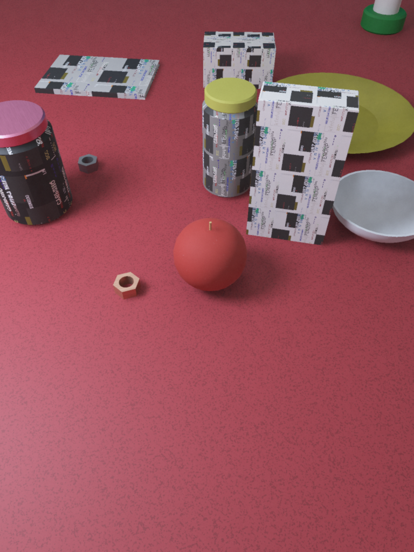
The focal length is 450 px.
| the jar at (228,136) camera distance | 53.3 centimetres |
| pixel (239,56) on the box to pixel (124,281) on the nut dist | 48.5 centimetres |
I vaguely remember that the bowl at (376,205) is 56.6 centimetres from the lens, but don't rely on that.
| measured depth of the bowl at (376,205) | 59.4 centimetres |
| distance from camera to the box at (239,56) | 76.7 centimetres |
